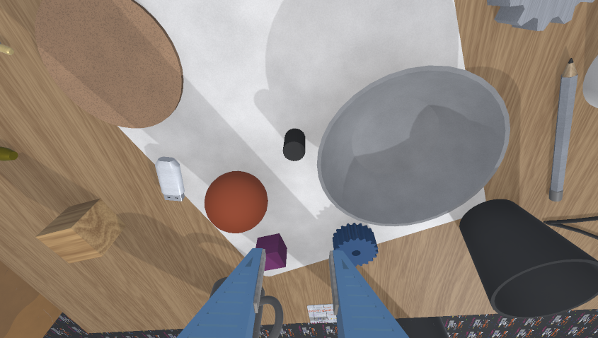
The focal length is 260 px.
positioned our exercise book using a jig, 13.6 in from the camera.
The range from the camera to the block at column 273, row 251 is 11.2 in.
